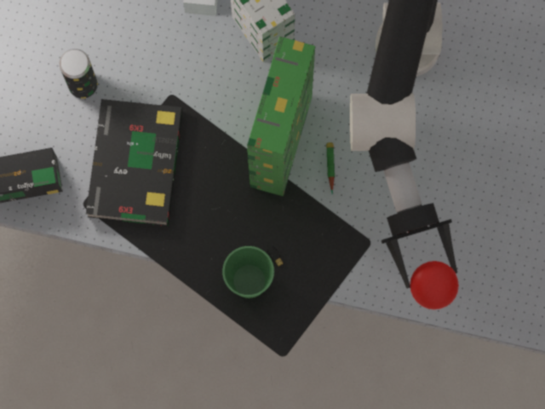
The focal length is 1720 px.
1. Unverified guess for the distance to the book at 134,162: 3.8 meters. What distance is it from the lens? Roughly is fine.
Relative to the camera, the book at 134,162 sits at a depth of 3 meters.
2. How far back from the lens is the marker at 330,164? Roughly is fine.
Seen from the camera, the marker at 330,164 lies at a depth of 3 meters.
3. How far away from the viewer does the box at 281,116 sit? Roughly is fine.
Relative to the camera, the box at 281,116 sits at a depth of 2.7 meters.
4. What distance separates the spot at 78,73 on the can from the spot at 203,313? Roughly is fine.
The 3D distance between the spot at 78,73 on the can and the spot at 203,313 comes to 0.9 meters.
